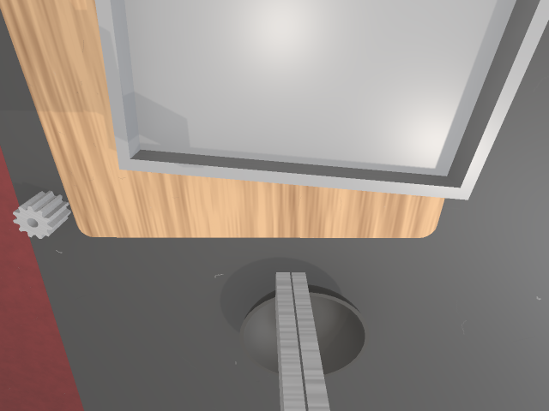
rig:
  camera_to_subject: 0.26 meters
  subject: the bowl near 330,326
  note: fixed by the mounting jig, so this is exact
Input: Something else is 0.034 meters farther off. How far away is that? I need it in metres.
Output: 0.294
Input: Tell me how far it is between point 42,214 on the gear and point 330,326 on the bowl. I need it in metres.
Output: 0.22
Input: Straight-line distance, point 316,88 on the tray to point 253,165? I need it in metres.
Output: 0.054
